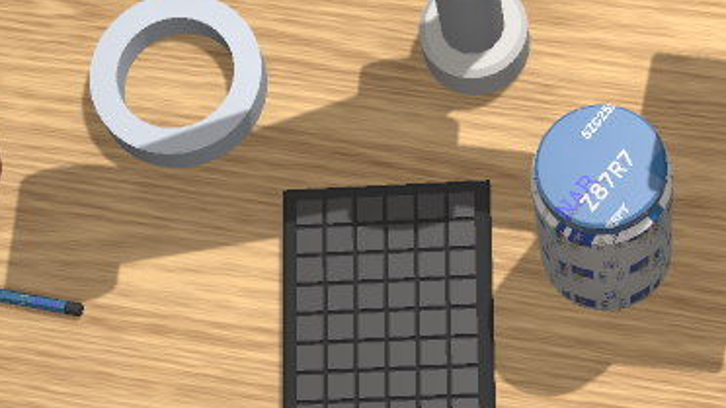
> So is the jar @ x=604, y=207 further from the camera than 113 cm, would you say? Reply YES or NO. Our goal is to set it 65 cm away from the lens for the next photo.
YES
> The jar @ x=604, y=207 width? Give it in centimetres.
8 cm
